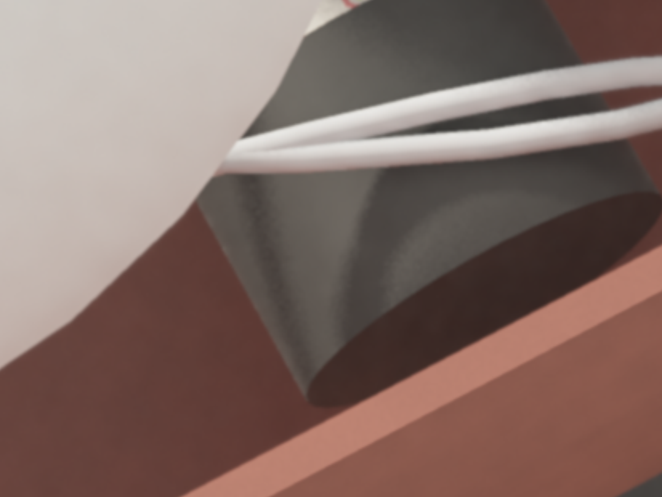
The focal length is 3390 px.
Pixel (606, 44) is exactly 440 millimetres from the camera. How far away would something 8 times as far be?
3520 millimetres
